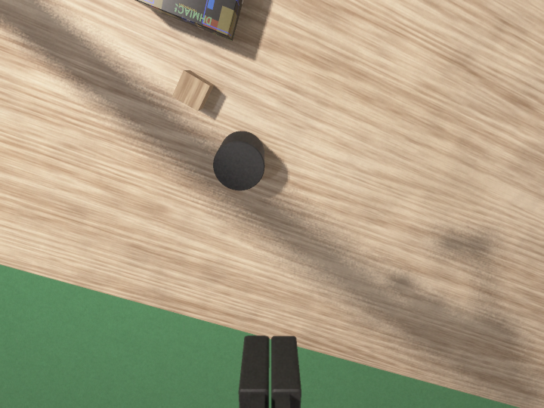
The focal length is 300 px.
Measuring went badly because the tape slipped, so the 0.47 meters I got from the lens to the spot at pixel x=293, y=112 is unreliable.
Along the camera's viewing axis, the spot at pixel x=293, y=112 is 0.396 meters out.
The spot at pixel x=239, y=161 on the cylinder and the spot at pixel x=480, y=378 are 0.686 meters apart.
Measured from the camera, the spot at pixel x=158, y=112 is 0.392 meters away.
